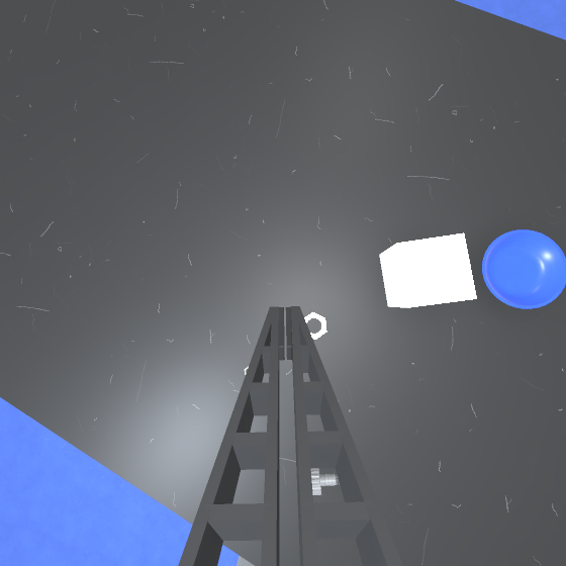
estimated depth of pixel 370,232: 30.7 centimetres
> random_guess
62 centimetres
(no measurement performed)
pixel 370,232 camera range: 30.7 centimetres
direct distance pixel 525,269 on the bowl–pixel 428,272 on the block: 13.4 centimetres
